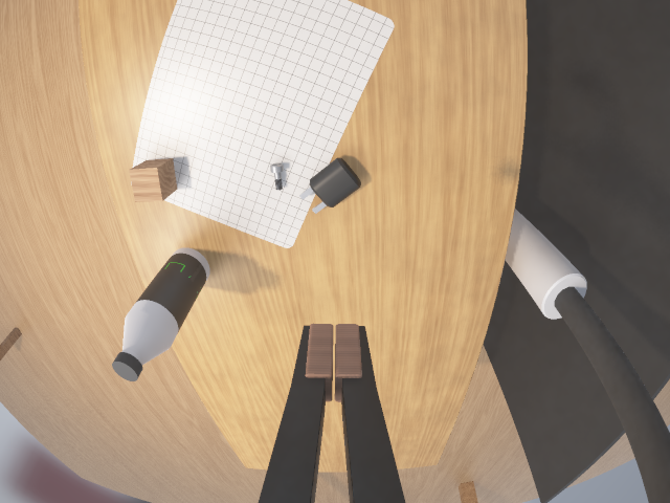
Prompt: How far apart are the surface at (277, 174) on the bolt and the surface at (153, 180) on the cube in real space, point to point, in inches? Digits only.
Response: 5.7

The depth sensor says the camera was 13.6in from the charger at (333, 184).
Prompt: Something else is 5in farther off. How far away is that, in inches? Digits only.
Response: 18.6

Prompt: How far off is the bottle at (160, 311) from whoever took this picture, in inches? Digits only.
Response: 12.3

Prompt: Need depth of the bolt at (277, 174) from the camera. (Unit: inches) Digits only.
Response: 14

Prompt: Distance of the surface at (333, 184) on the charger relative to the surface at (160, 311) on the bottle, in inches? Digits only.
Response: 9

